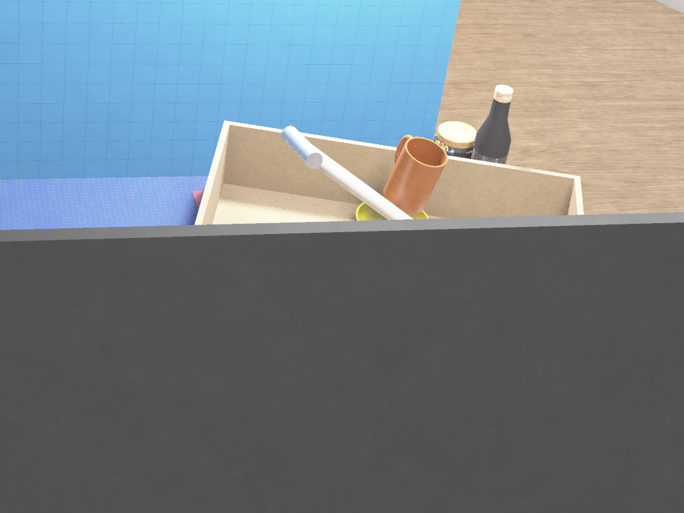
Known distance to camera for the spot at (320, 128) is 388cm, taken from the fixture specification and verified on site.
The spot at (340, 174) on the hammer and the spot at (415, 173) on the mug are 16cm apart.
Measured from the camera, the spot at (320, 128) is 388cm away.
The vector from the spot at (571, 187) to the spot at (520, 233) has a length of 114cm.
